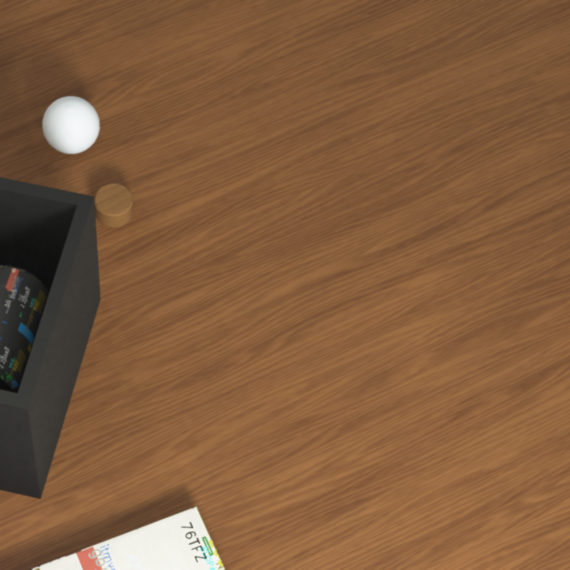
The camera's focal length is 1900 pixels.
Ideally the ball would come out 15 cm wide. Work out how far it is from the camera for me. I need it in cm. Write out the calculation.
Real size ≈ 5.2 cm
Opposite edges: (42, 125), (99, 125)
Apparent size = 99 - 42 = 57 px
Distance = focal length * real size / apparent size = 1900 * 5.2 / 57 = 173.3 cm
